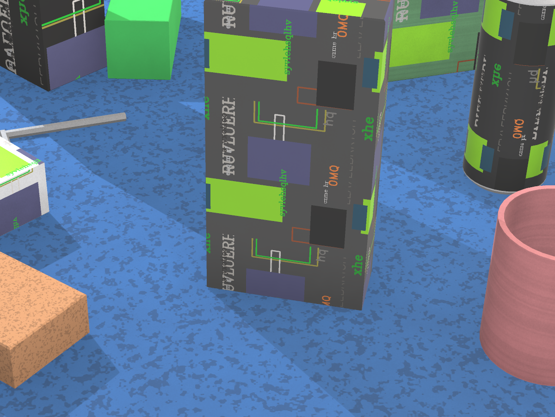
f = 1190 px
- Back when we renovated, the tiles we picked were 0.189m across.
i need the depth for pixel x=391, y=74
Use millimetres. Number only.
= 858
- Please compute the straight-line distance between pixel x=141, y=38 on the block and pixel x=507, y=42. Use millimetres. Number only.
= 277
